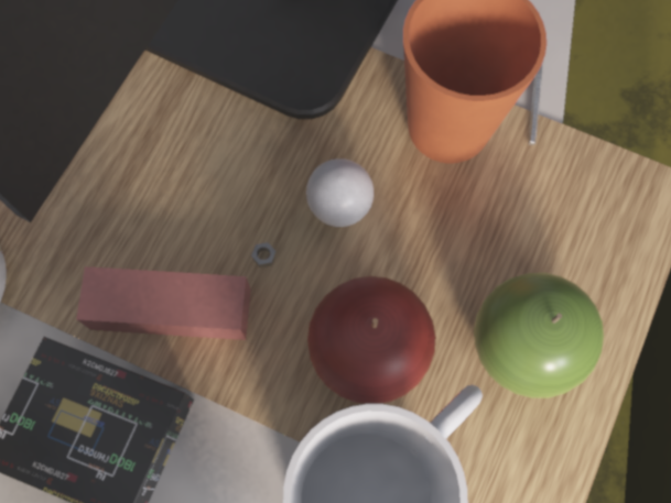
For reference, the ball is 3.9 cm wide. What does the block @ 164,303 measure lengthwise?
9.6 cm

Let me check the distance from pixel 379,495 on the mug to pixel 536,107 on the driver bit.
26.5 cm

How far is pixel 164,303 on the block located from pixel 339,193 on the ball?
11.8 cm

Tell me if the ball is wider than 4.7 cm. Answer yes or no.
no

